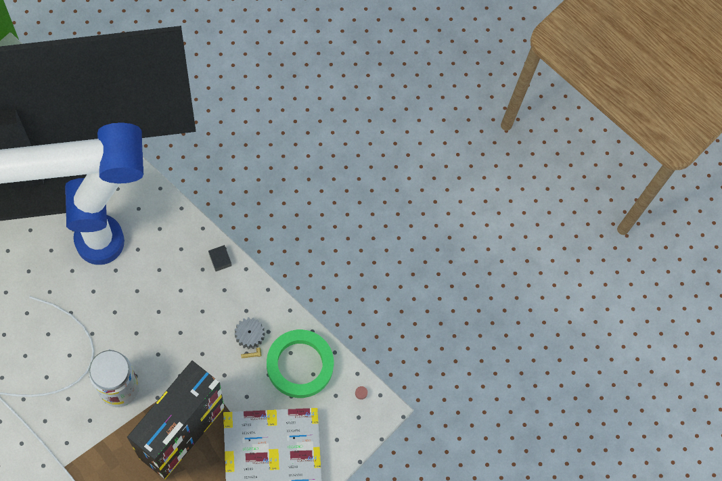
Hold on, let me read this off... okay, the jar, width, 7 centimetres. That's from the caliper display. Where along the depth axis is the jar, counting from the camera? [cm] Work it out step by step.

Real span ≈ 7.0 cm (from the question)
Endpoints: (95, 388), (132, 369)
Span in the image = √((132 − 95)² + (388 − 369)²) = 42 px
Focal length ≈ 1390 px
Distance = focal length × real span / span in the image = 1390 × 7.0 / 42 = 231.7 cm
